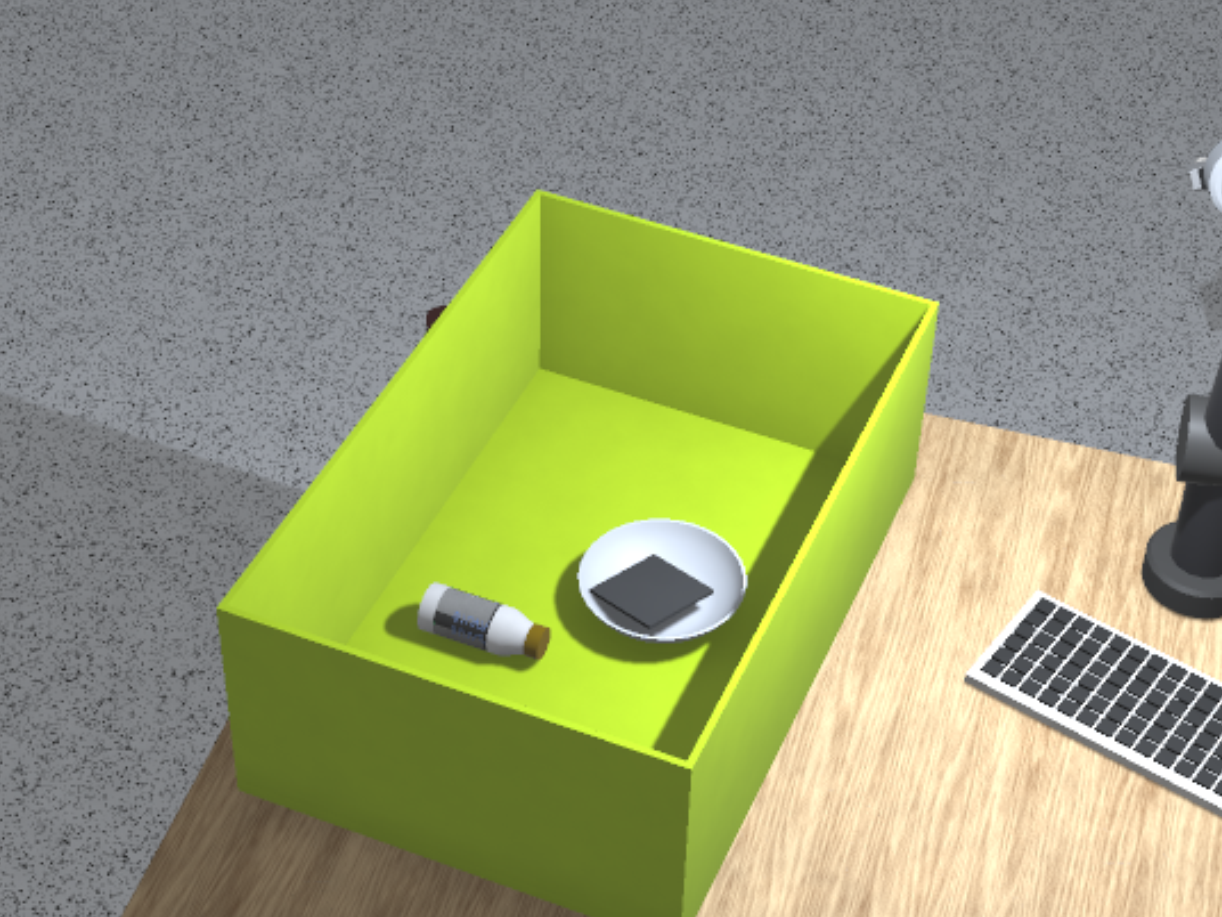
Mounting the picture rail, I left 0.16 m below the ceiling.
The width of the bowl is 0.15 m.
